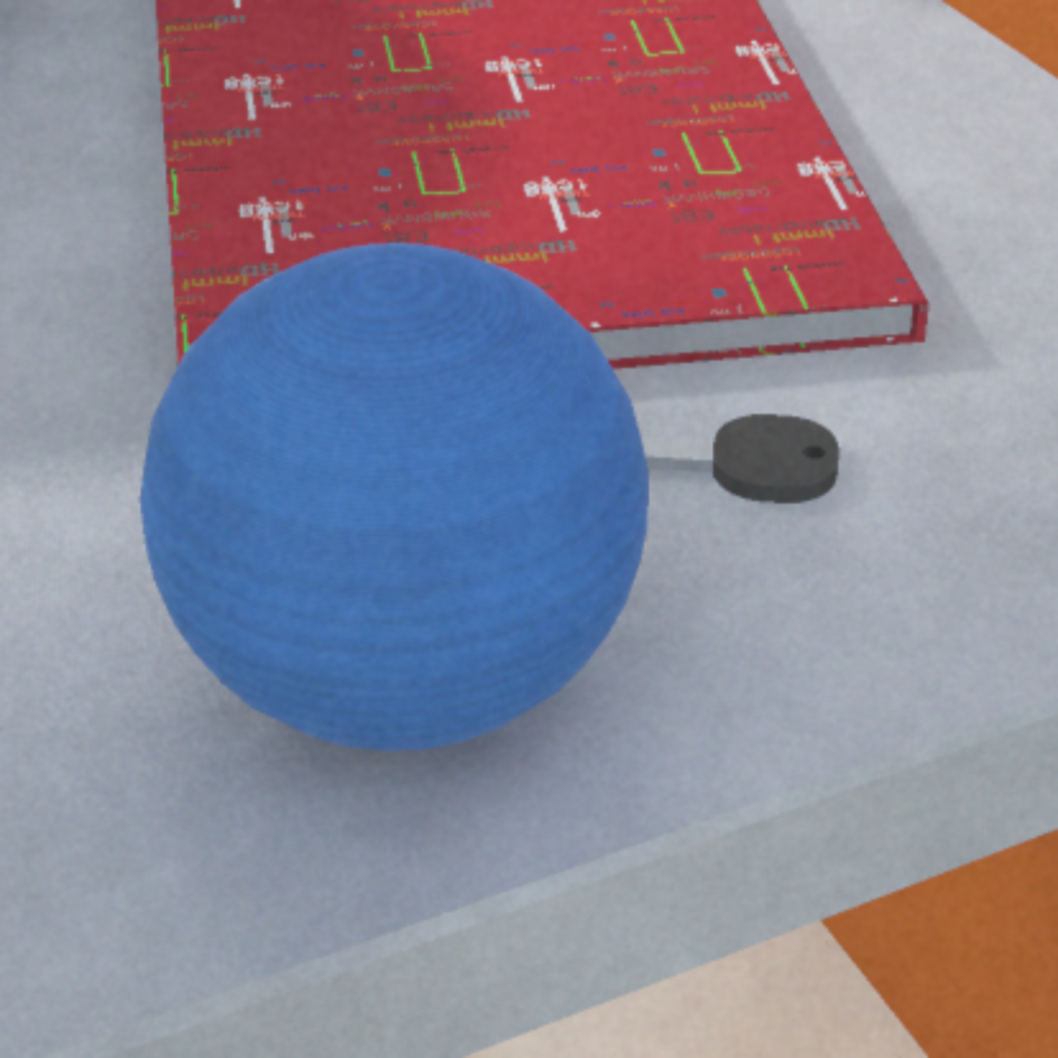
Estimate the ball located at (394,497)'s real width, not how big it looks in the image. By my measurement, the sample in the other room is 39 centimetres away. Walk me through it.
Depth ≈ 32.5 cm
Edge pixels: (216, 676), (574, 318)
Size in pixels = √((574 − 216)² + (676 − 318)²) = 506 px
Focal length ≈ 2340 px
Physical size = depth × size in pixels / focal length = 32.5 × 506 / 2340 = 7.0 cm
